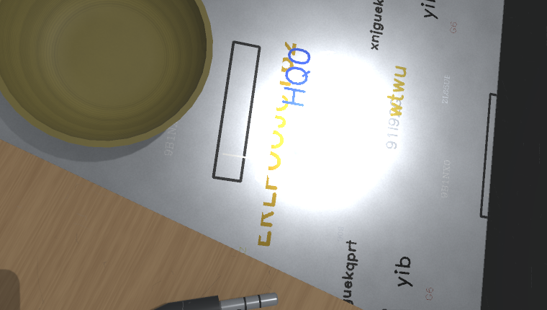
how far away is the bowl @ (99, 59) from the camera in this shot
22.5 centimetres
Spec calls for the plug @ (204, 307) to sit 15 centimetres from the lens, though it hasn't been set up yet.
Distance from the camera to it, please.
21.5 centimetres
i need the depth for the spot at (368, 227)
24.9 centimetres
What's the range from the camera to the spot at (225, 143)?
23.7 centimetres
